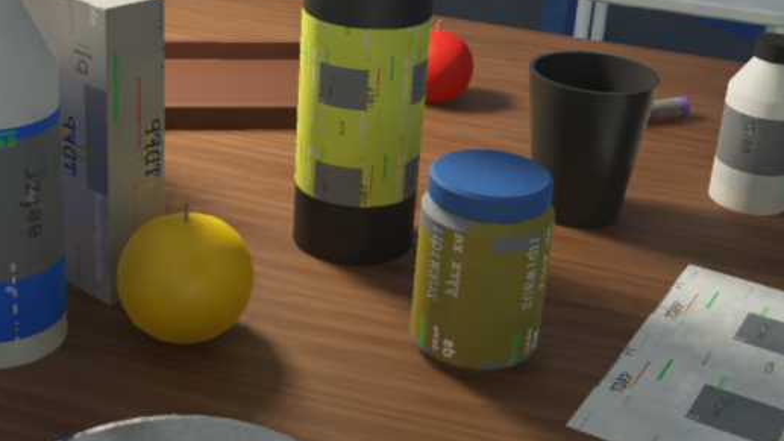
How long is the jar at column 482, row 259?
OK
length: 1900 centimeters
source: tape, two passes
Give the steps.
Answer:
1900 centimeters can't be right, so I'll go by the picture.
Distance ≈ 65.8 cm
Opposite edges: (467, 371), (495, 150)
Apparent size = √((495 − 467)² + (371 − 150)²) = 223 px
Focal length ≈ 1250 px
True size = distance × apparent size / focal length = 65.8 × 223 / 1250 = 11.7 cm
